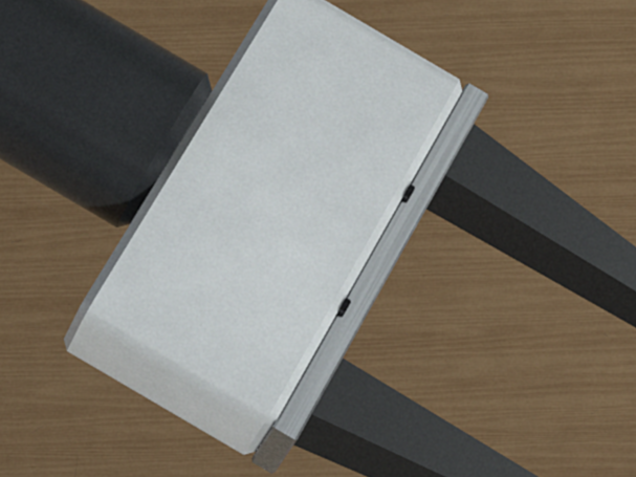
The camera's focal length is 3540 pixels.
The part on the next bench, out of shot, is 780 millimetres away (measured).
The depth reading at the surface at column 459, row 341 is 2043 millimetres.
